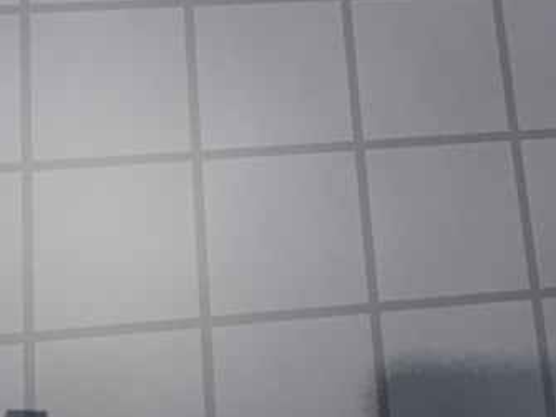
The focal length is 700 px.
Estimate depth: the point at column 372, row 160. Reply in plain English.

140 millimeters.

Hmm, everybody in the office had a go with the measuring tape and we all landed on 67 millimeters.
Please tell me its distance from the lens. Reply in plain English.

Using the given value, 67 millimeters.

